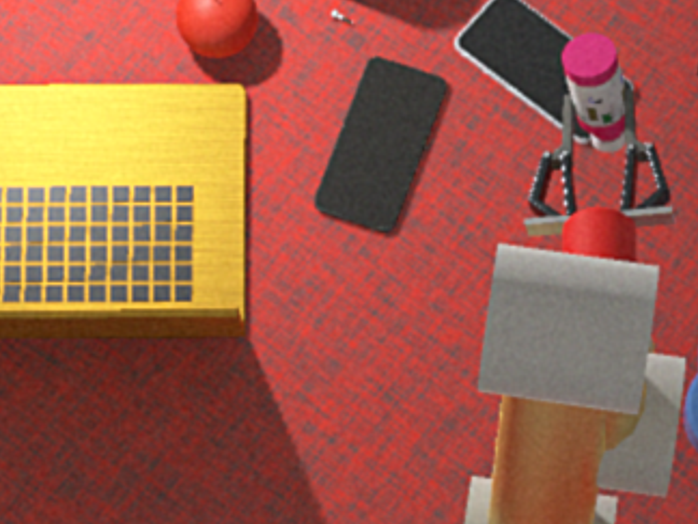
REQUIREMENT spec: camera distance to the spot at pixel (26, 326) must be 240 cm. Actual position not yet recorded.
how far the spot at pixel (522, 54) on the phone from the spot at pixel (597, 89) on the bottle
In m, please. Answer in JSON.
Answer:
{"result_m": 0.37}
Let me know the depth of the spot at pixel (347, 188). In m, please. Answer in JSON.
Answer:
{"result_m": 3.37}
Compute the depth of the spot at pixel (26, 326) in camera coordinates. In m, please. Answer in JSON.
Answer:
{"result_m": 3.2}
